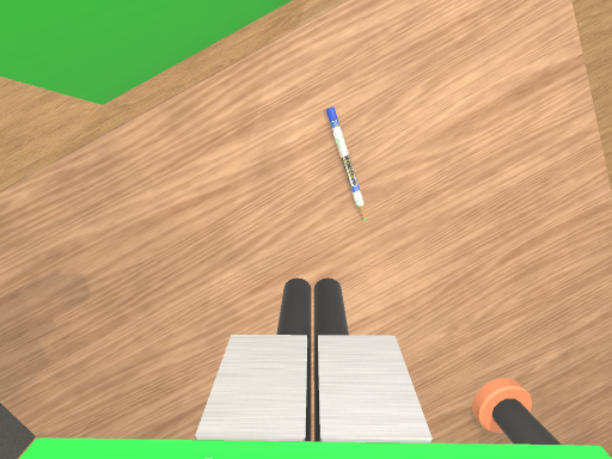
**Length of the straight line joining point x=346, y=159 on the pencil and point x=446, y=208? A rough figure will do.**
approximately 16 centimeters

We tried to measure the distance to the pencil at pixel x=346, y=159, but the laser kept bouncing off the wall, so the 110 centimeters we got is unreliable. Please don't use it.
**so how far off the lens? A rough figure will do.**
approximately 36 centimeters

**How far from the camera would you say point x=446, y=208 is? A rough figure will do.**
approximately 40 centimeters

